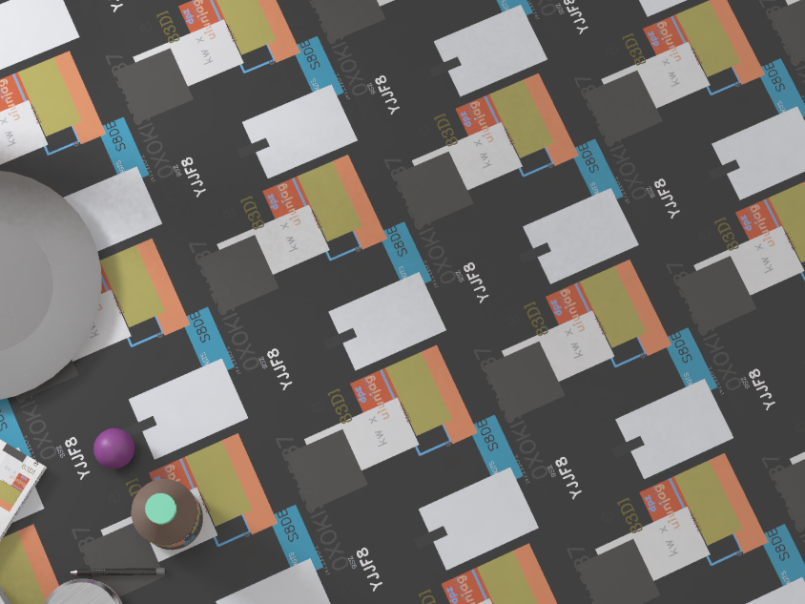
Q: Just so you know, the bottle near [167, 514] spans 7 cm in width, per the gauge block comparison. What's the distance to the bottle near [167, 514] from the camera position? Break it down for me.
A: True span = 7.0 cm, as given
Edges: (141, 489), (192, 540)
Apparent span = sqrt((192 - 141)**2 + (540 - 489)**2) = 72 px
Focal length ~ 1710 px
Depth = focal length * true span / apparent span = 1710 * 7.0 / 72 = 166.2 cm
